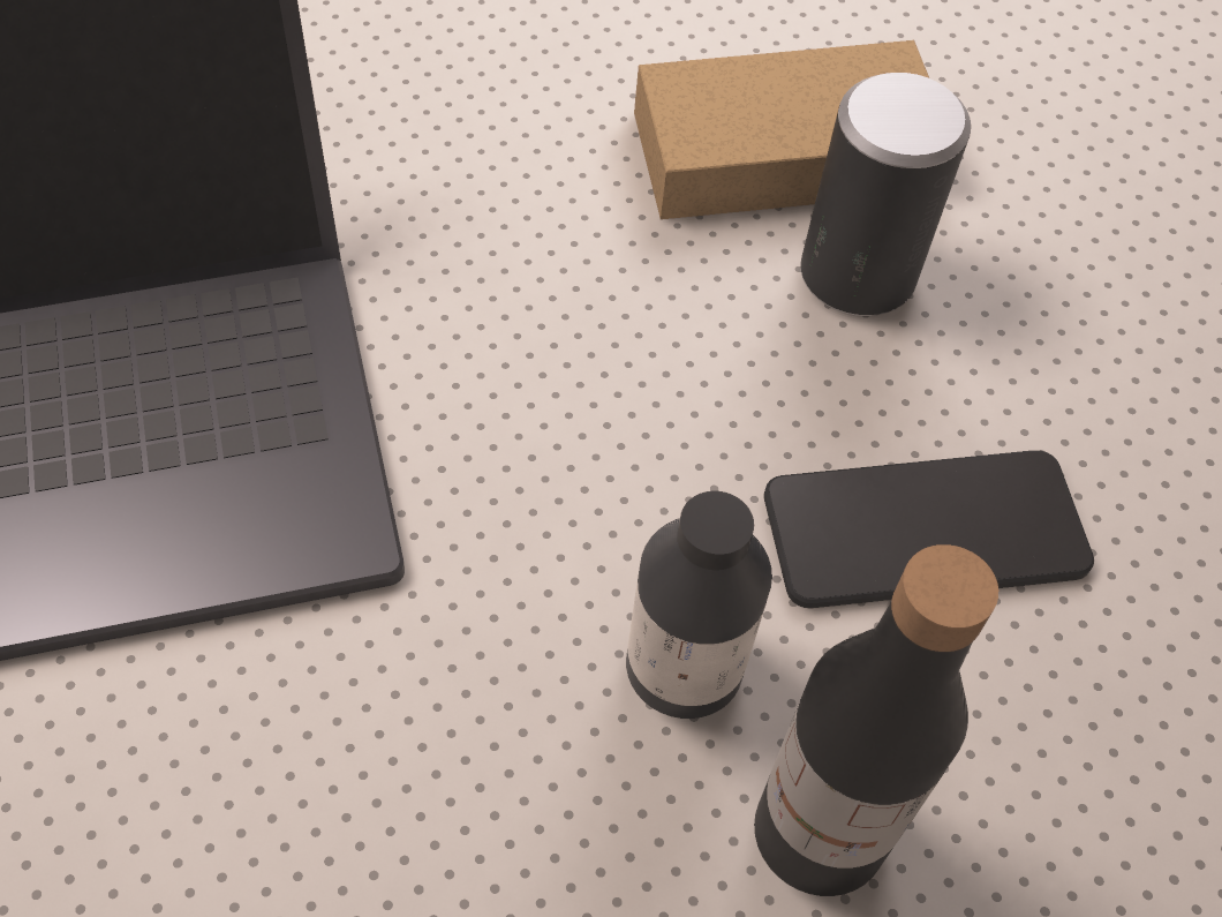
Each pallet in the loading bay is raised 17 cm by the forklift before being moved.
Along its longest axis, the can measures 13.1 cm.
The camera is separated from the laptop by 78.7 cm.
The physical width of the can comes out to 6.4 cm.
